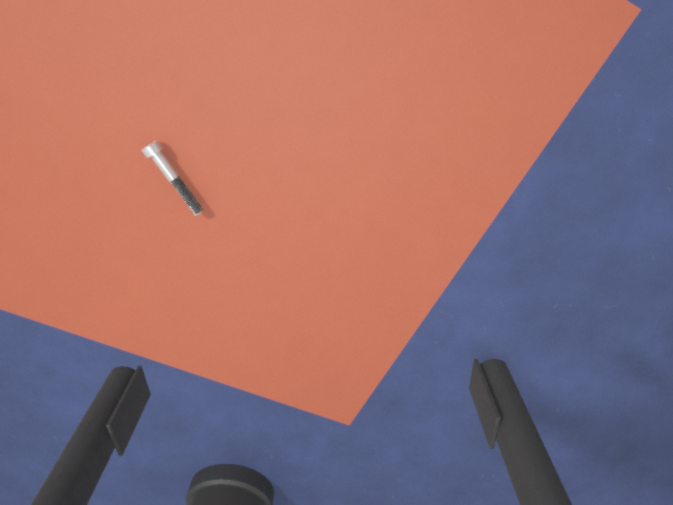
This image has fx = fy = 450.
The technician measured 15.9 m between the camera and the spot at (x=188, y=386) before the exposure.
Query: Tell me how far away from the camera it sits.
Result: About 15.9 in, going by the photo. Is 15.9 m a typo?
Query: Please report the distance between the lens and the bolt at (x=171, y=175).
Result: around 11.6 in
